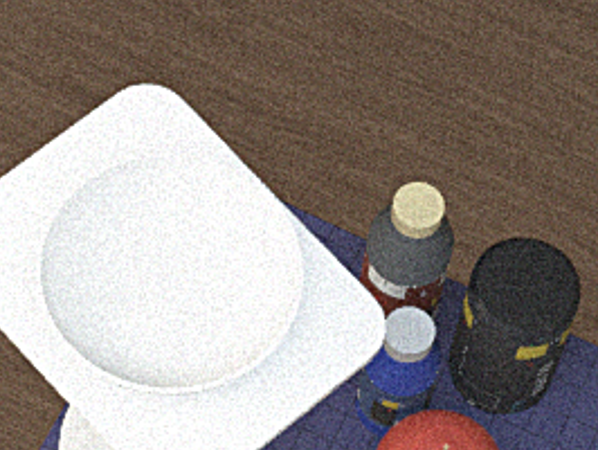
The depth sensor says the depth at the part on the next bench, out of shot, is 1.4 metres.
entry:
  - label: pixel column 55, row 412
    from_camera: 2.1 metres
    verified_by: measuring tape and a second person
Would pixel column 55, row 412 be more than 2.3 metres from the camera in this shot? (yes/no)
No.
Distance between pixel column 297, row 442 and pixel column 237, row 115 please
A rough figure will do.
Roughly 0.8 metres.
